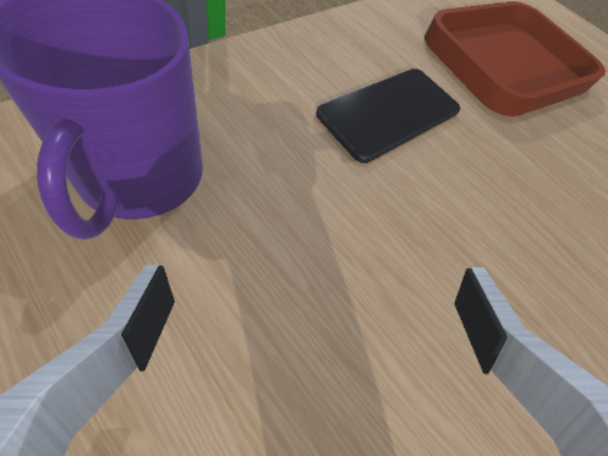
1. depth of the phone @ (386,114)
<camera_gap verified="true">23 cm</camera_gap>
23 cm.
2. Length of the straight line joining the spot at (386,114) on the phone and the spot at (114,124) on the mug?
Roughly 17.2 cm.
